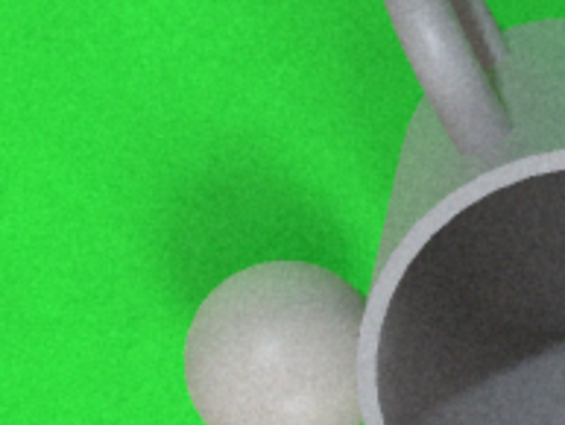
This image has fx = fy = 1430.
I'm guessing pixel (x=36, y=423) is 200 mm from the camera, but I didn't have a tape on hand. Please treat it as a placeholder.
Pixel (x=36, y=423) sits 348 mm from the camera.
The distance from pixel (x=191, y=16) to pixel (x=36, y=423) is 106 mm.
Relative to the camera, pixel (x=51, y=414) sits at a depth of 347 mm.
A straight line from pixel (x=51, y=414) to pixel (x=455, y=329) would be 105 mm long.
